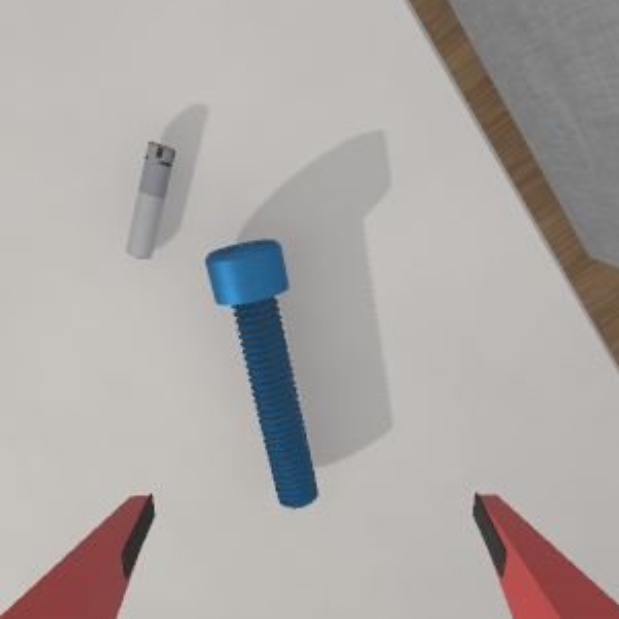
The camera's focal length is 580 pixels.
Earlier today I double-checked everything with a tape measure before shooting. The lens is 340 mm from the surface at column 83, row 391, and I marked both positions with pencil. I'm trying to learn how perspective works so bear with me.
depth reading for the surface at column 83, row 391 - 340 mm
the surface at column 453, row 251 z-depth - 322 mm
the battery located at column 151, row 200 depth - 302 mm
